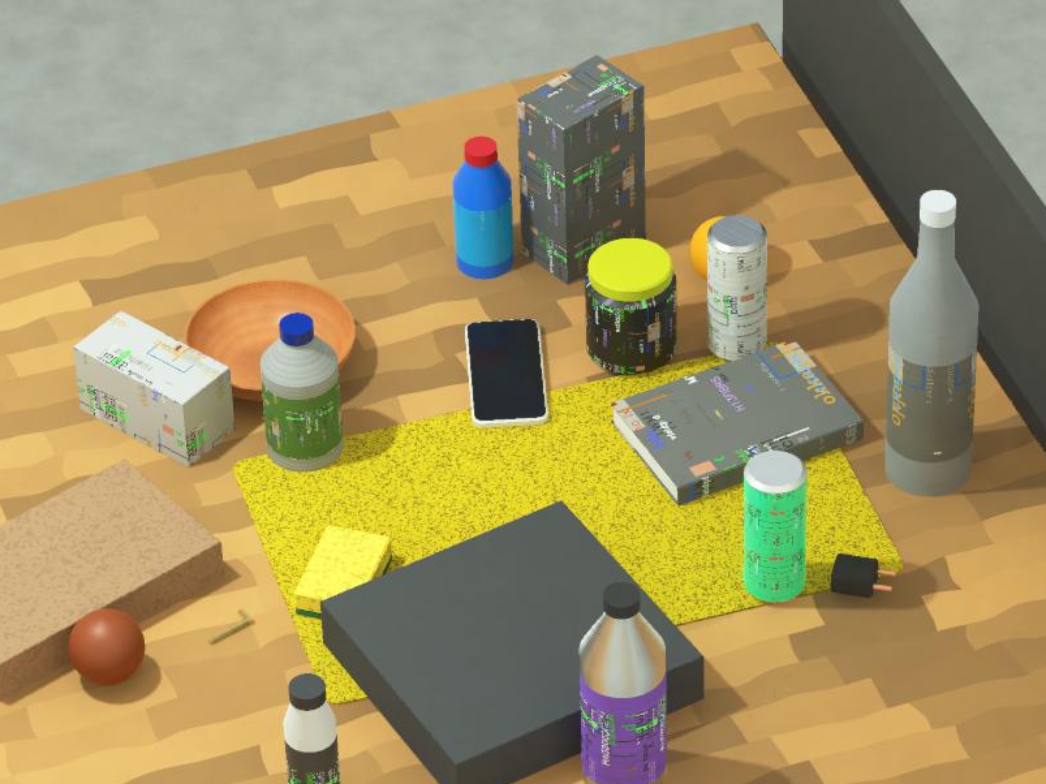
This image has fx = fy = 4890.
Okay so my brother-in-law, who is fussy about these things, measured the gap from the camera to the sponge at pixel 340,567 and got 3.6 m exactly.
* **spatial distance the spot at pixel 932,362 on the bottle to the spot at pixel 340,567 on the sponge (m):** 0.46
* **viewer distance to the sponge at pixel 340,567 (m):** 3.6
